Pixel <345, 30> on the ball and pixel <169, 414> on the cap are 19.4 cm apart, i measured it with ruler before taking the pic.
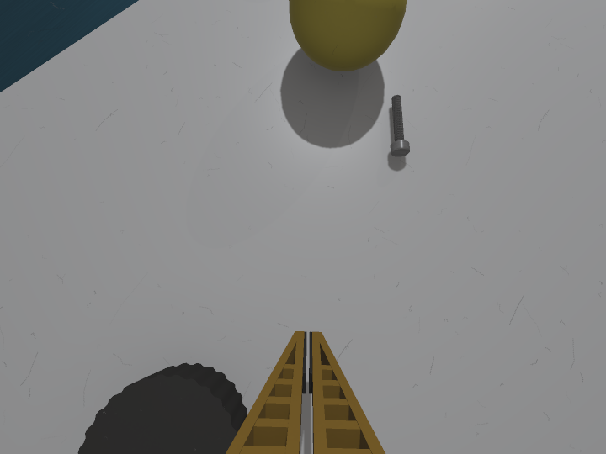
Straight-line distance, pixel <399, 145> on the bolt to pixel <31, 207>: 21.3 cm.
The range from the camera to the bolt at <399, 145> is 18 cm.
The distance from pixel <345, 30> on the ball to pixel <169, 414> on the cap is 19.4 cm.
